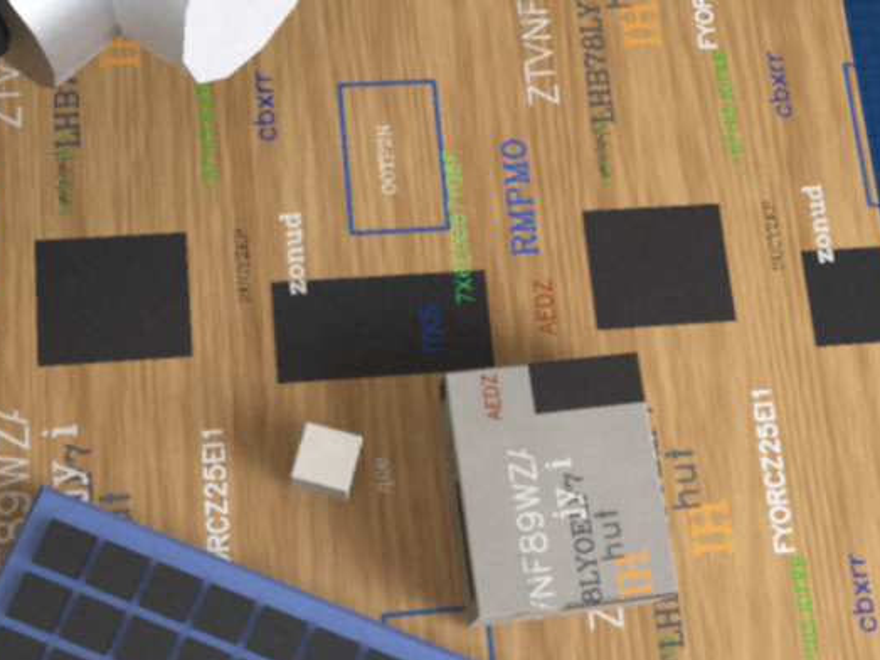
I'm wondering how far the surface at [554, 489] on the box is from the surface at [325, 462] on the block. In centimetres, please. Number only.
7.9
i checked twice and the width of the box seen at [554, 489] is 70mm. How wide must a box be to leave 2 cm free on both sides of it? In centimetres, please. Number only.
11
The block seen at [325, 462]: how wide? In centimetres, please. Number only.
1.9
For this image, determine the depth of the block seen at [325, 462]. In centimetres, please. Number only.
47.7
